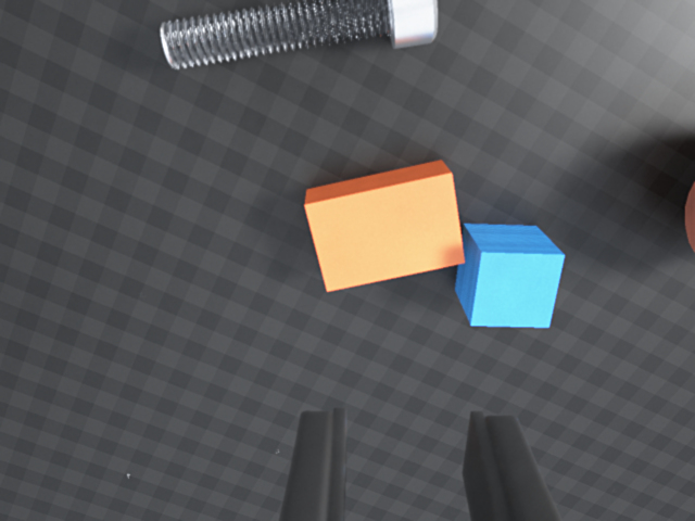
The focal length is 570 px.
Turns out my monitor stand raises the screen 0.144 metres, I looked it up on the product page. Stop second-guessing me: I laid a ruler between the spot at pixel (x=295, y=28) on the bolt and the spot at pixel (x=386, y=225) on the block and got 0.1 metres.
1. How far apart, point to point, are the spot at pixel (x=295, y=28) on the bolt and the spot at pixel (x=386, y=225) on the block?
0.1 metres
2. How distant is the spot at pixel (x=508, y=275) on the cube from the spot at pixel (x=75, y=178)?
0.228 metres
